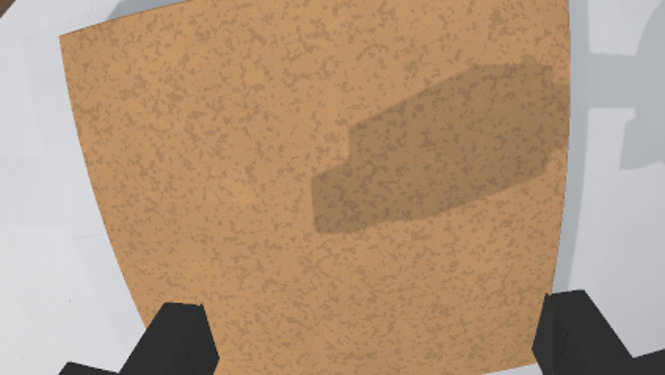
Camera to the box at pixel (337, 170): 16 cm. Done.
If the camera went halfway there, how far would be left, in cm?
8 cm
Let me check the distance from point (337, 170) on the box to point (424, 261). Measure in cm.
around 5.6 cm
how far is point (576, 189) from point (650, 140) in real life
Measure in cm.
around 5.6 cm
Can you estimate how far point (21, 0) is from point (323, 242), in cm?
around 21.3 cm
